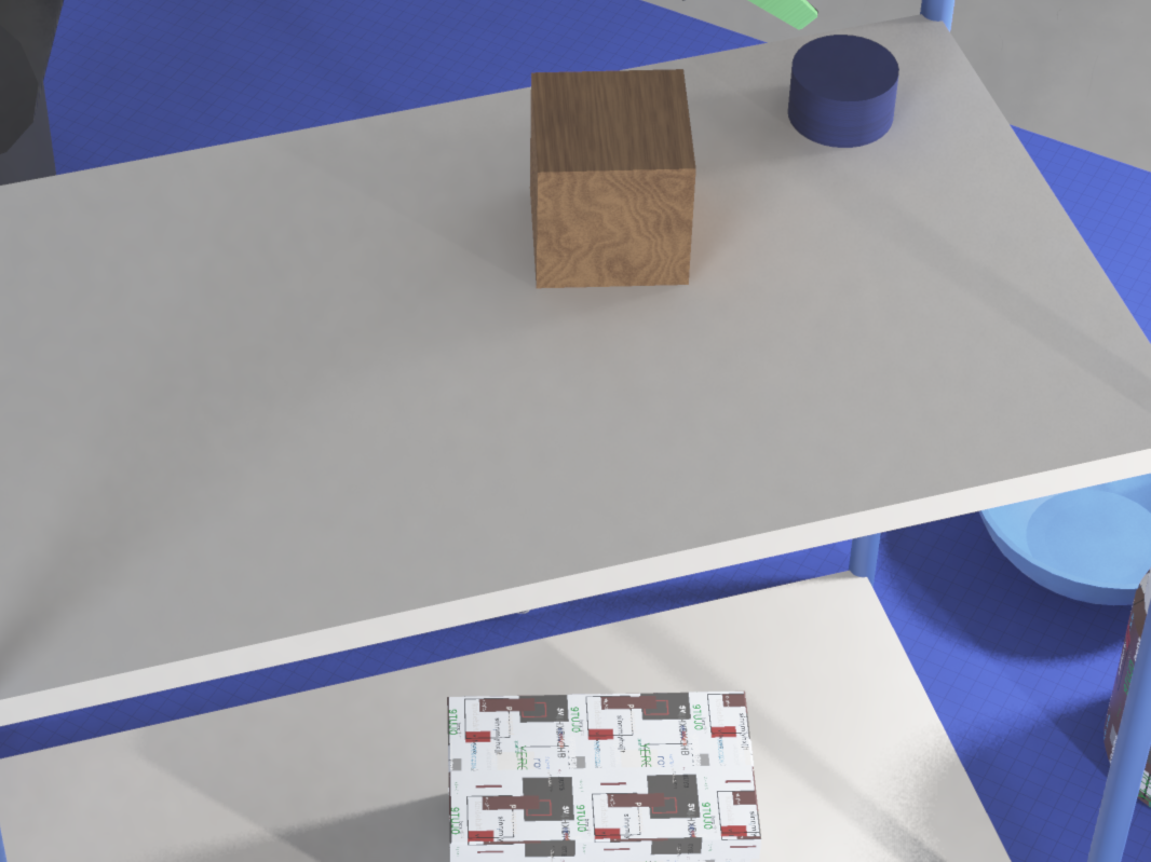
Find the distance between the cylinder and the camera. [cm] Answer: 105.9
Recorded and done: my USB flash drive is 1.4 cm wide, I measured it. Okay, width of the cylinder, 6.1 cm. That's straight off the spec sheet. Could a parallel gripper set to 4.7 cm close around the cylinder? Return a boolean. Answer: False
